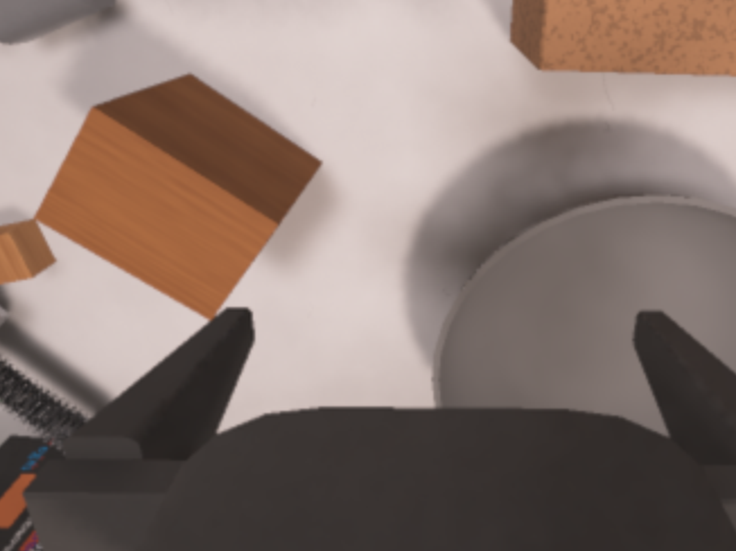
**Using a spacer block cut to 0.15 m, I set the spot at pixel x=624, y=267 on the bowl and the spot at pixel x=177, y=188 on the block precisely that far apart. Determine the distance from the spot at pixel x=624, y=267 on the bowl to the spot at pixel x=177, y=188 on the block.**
0.15 m

